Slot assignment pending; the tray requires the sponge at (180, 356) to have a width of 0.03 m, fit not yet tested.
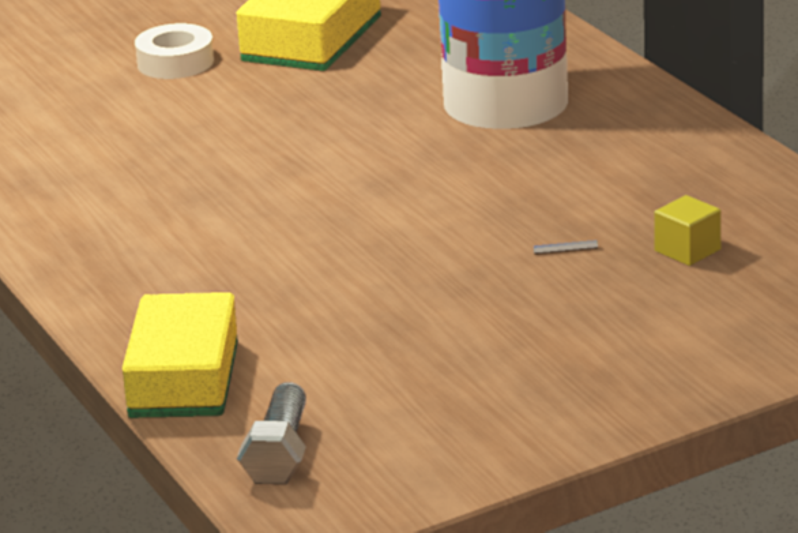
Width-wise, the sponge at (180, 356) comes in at 0.06 m.
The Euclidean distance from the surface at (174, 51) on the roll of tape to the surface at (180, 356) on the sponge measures 0.46 m.
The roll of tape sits 1.95 m from the camera.
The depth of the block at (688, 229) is 1.65 m.
